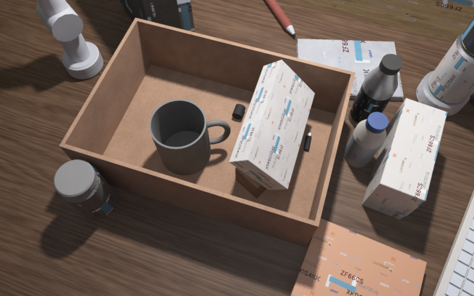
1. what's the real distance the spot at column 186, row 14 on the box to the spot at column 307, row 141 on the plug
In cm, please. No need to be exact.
35cm.
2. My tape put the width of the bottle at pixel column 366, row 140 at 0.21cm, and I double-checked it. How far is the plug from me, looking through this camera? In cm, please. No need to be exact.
69cm.
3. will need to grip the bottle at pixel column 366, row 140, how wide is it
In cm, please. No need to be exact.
About 5cm, going by the photo. Is 0.21cm a typo?
